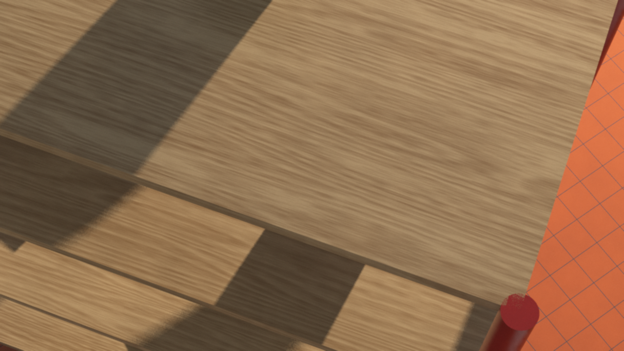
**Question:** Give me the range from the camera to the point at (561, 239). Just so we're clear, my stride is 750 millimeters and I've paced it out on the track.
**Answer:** That's 1299 millimeters.

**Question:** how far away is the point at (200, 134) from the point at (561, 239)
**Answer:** It comes to 683 millimeters.

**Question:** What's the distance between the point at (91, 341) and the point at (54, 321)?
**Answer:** That's roughly 44 millimeters.

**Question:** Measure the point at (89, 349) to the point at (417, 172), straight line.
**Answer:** Roughly 623 millimeters.

